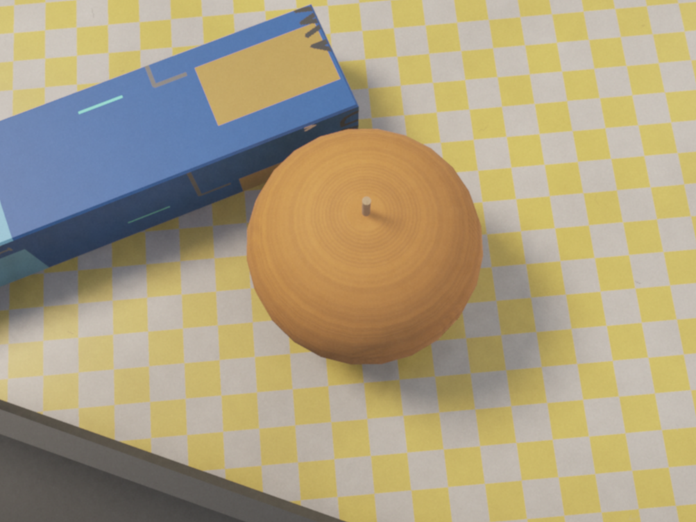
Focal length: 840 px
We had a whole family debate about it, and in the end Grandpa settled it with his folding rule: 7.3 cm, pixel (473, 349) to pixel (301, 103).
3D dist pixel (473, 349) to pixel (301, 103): 7.3 cm
